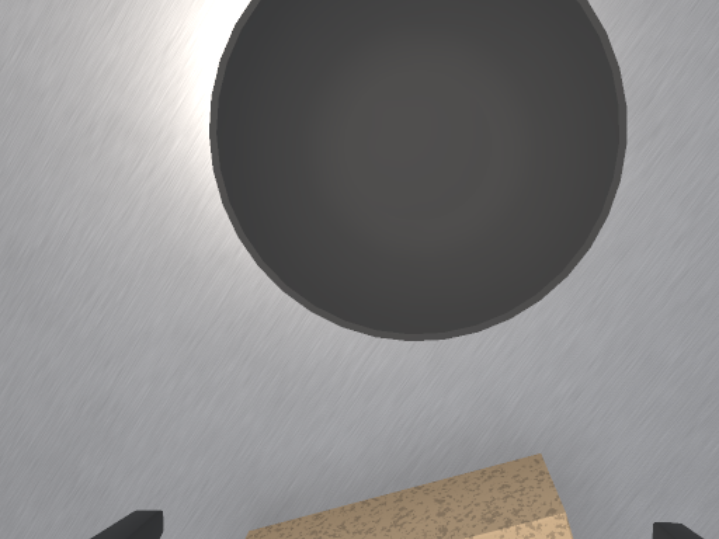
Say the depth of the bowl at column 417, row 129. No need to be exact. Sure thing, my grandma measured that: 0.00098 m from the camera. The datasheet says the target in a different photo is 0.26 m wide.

That 0.00098 m doesn't fit this picture. I'd estimate 0.26 m.

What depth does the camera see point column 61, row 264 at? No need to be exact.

0.3 m.

